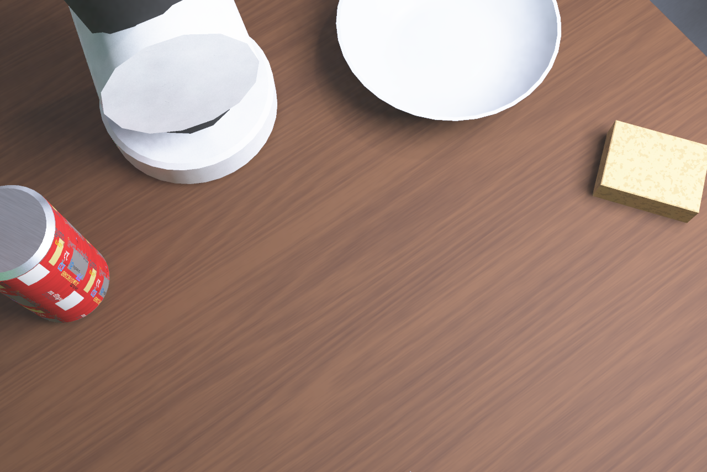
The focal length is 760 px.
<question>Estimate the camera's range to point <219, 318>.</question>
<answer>I'd estimate 0.59 m.</answer>
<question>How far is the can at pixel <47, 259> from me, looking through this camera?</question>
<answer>It's 0.488 m away.</answer>
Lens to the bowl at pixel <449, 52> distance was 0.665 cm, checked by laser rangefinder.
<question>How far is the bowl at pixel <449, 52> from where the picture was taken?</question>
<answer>0.665 cm can't be right. It looks like about 0.665 m.</answer>
